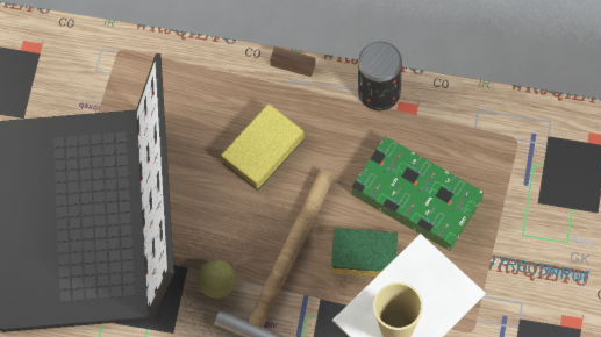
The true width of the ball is 0.05 meters.
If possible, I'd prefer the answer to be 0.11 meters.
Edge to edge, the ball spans 0.05 meters.
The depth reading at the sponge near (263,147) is 3.21 meters.
